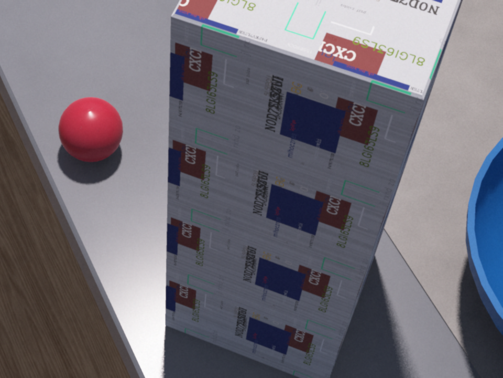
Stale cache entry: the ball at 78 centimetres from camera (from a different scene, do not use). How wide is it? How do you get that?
Distance ≈ 53.2 cm
Endpoints: (67, 106), (113, 152)
Size in pixels = √((113 − 67)² + (152 − 106)²) = 65 px
Focal length ≈ 1120 px
True size = distance × size in pixels / focal length = 53.2 × 65 / 1120 = 3.1 cm
